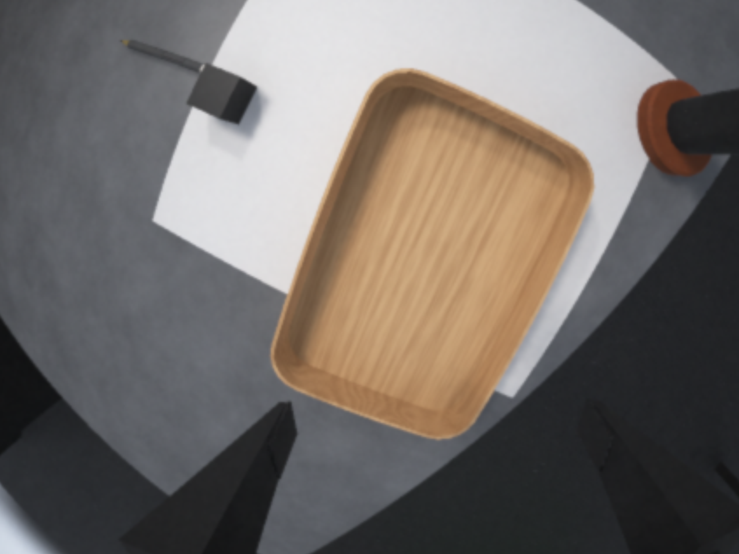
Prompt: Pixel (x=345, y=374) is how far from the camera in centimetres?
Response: 32.6

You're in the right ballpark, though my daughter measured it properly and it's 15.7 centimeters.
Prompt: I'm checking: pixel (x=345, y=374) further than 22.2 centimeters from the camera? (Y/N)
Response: N

